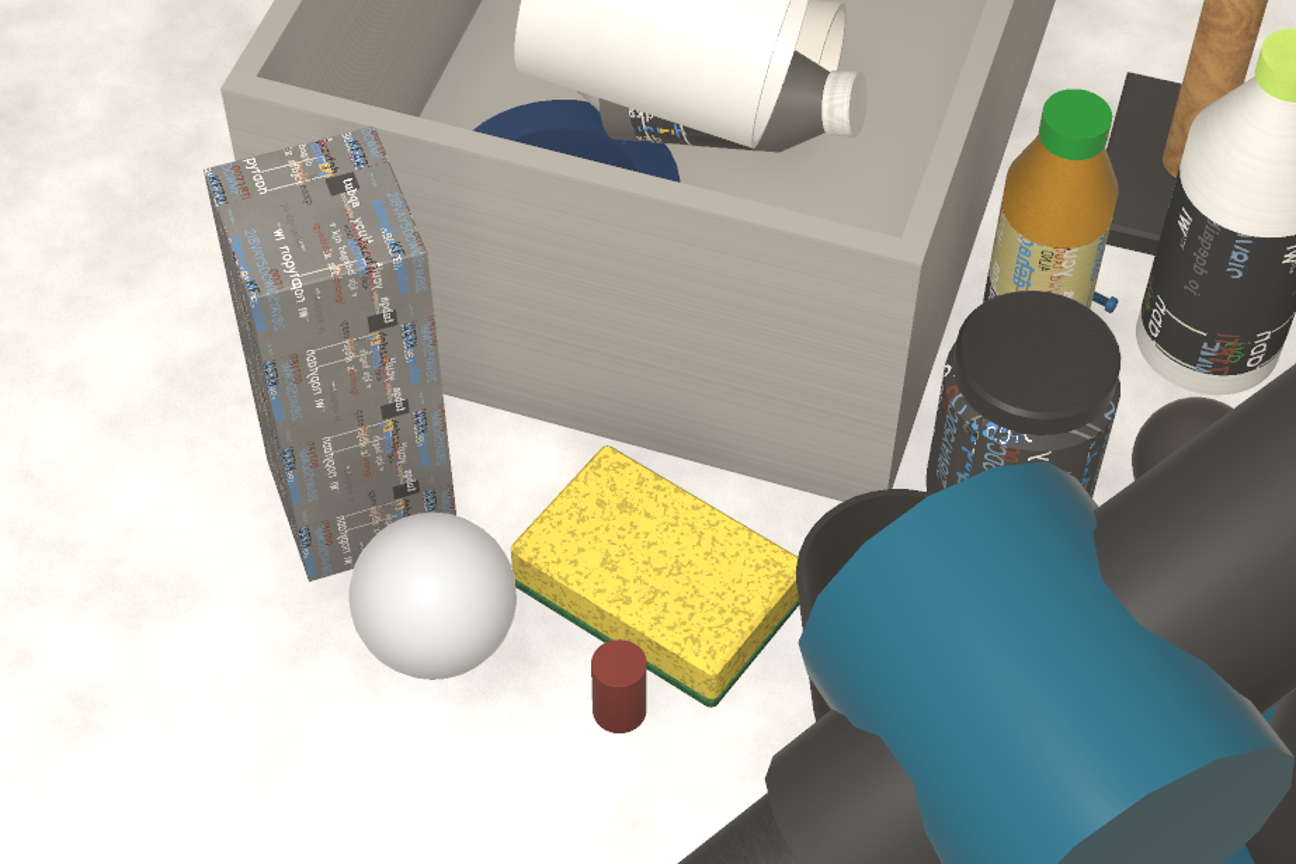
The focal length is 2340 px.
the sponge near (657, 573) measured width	0.074 metres.
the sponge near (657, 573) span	0.113 metres.
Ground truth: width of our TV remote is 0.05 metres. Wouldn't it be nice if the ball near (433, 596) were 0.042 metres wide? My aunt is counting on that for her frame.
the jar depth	0.973 metres.
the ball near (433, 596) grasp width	0.069 metres.
